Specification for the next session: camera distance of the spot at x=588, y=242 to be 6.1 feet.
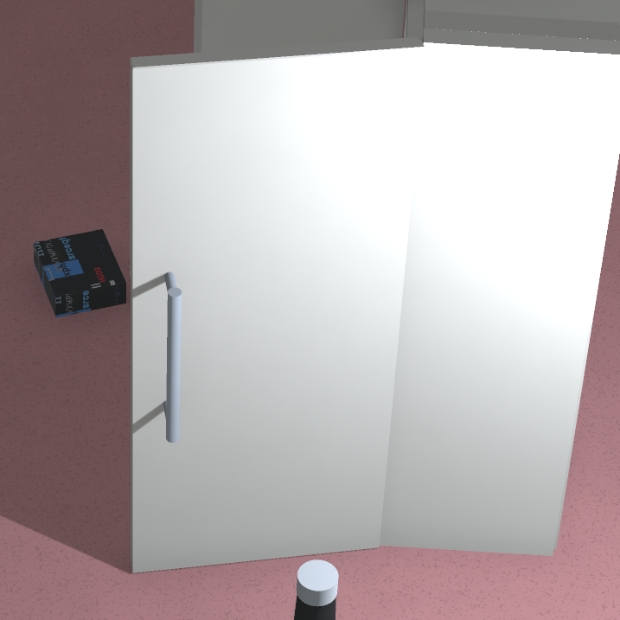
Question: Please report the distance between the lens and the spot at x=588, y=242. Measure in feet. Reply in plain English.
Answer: The scene depth at the spot at x=588, y=242 is 7 feet.

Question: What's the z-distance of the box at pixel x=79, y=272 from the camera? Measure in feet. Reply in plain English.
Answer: In camera coordinates, the box at pixel x=79, y=272 has a depth of 8.5 feet.

